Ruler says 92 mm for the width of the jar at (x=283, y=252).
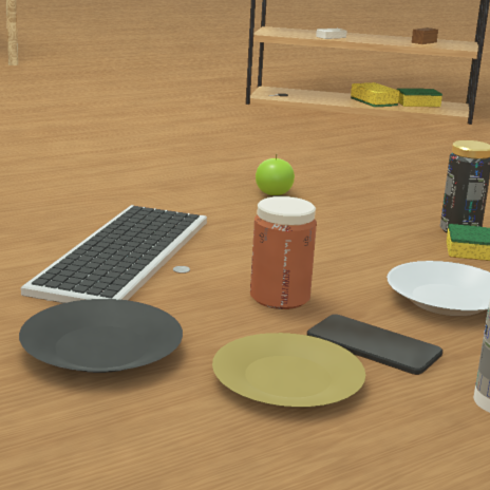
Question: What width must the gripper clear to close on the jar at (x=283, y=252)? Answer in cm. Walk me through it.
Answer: Physical size: about 9.2 cm (from the question)
No estimate is needed, so the answer is 9.2 cm.
